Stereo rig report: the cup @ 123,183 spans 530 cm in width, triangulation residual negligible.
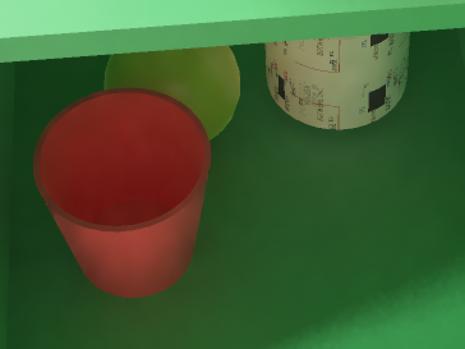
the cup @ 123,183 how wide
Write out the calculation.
530 cm can't be right, so I'll go by the picture.
Distance ≈ 74.5 cm
Edges: (34, 173), (201, 205)
Size in pixels = √((201 - 34)² + (205 - 173)²) = 170 px
Focal length ≈ 1630 px
Actual size = distance × size in pixels / focal length = 74.5 × 170 / 1630 = 7.8 cm
